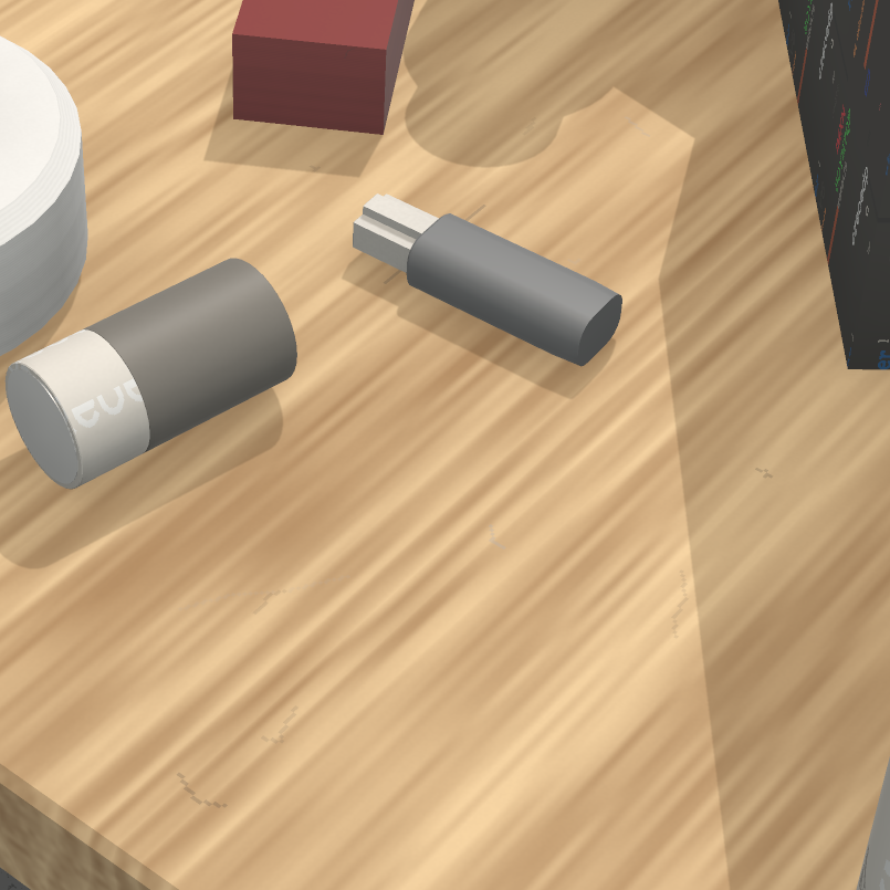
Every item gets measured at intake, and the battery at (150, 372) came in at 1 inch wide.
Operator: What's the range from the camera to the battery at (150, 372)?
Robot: It's 19.2 inches away.
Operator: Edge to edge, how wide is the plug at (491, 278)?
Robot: 0.7 inches wide.
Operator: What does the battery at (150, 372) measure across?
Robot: 1 inch, as you mentioned.
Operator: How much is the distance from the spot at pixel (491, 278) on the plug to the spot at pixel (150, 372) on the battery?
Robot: 3 inches
